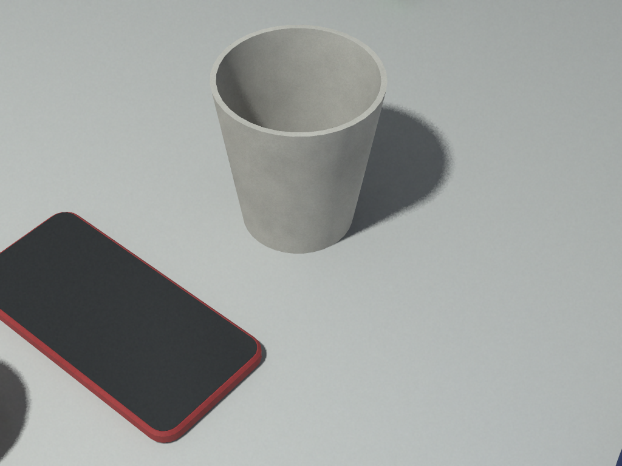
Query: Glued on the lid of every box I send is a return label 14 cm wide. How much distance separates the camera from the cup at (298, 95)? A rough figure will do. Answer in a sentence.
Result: The range from the camera to the cup at (298, 95) is 60 cm.
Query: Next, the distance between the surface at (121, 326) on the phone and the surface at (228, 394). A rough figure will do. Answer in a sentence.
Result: The distance from the surface at (121, 326) on the phone to the surface at (228, 394) is 6 cm.
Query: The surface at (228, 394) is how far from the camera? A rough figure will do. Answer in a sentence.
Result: The surface at (228, 394) has a depth from the camera of 53 cm.
